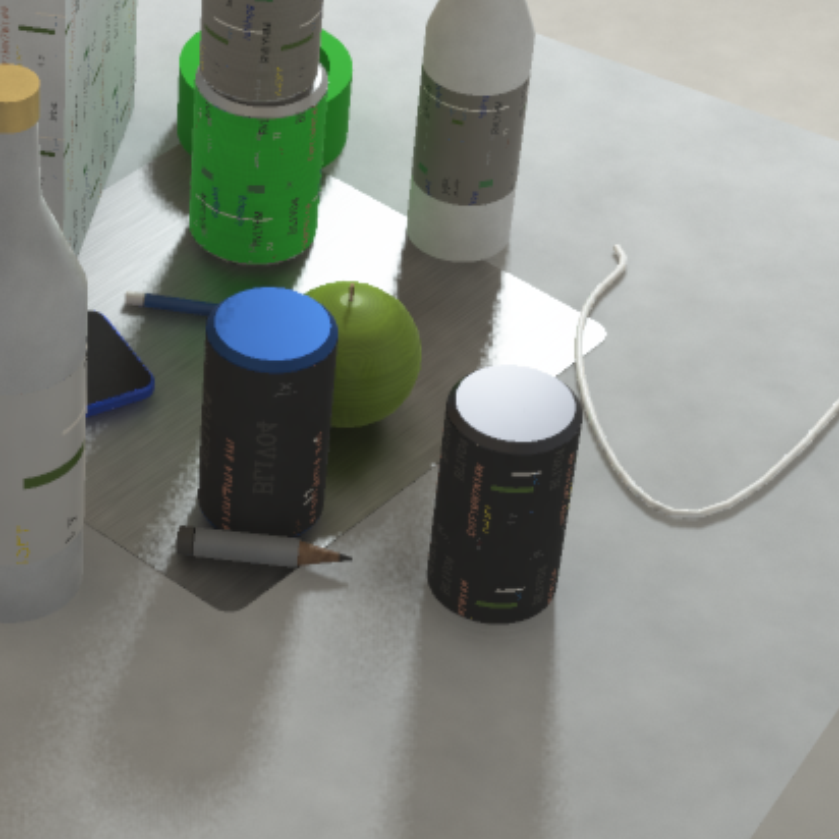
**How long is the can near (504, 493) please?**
0.13 m.

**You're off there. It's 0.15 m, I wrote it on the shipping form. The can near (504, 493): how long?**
0.15 m.

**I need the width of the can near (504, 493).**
0.07 m.

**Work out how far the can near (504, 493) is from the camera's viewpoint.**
1.76 m.

